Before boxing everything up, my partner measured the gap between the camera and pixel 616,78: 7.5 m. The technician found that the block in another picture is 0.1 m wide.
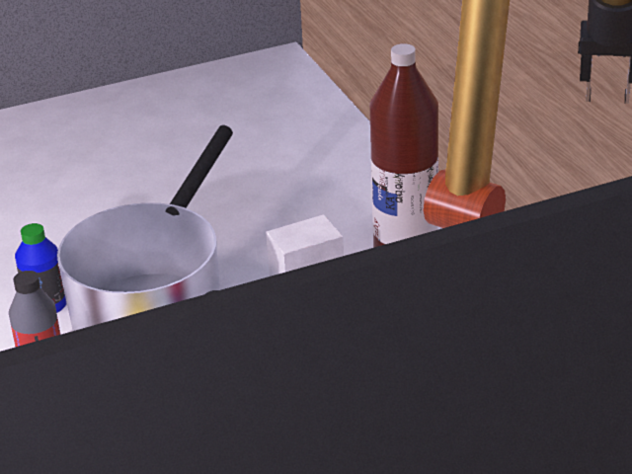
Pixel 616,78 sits 7.5 m from the camera.
